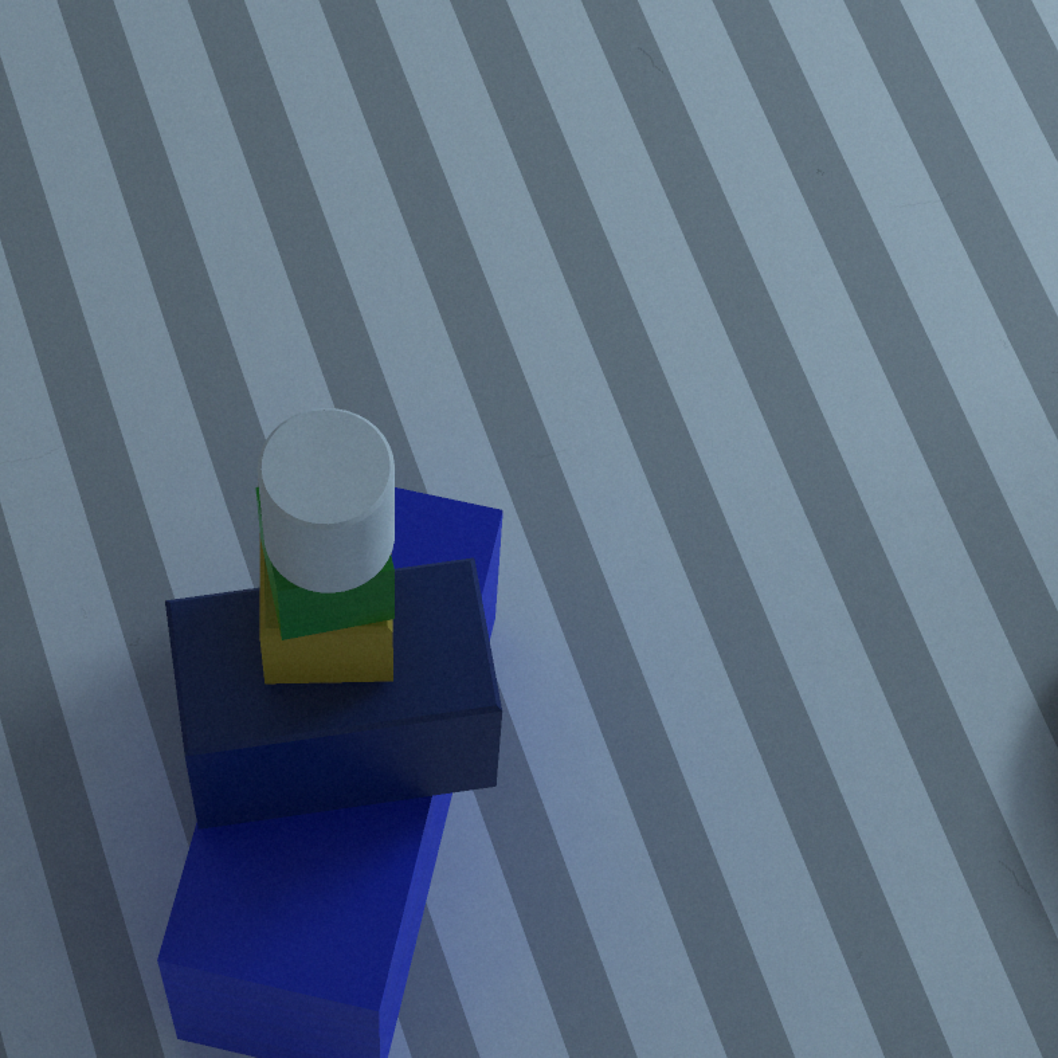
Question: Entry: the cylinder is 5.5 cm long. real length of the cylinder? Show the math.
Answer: Physical size = 5.5 cm (as stated)
Answer: 5.5 cm
